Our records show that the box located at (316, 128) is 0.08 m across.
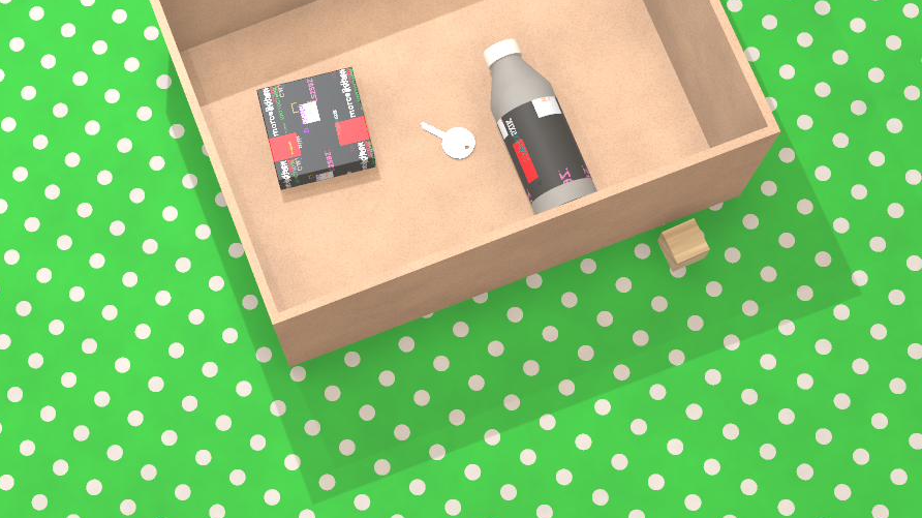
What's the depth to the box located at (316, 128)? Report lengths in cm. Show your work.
Real size ≈ 8.0 cm (given)
Edge pixels: (269, 139), (364, 116)
Size in pixels = √((364 - 269)² + (139 - 116)²) = 98 px
Focal length ≈ 1740 px
Distance = focal length × real size / size in pixels = 1740 × 8.0 / 98 = 142.0 cm
